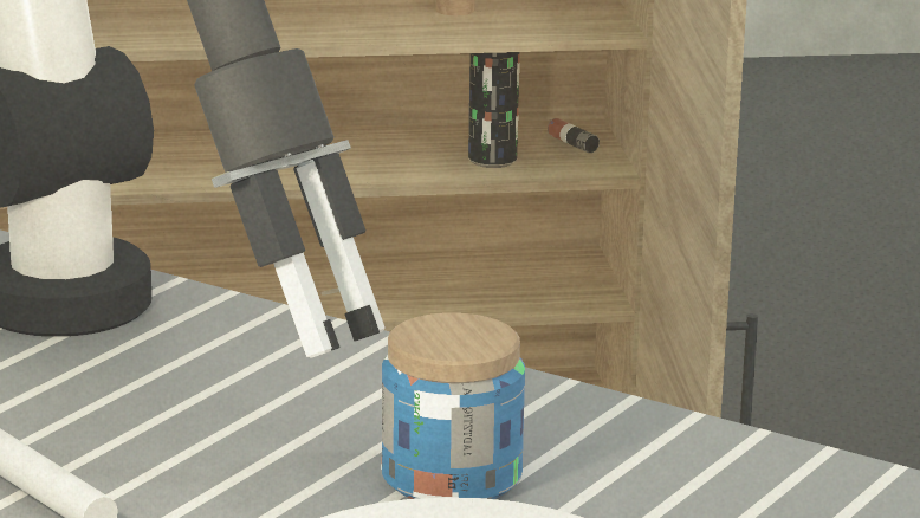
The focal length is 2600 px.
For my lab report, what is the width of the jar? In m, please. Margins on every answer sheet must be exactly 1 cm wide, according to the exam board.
roughly 0.09 meters

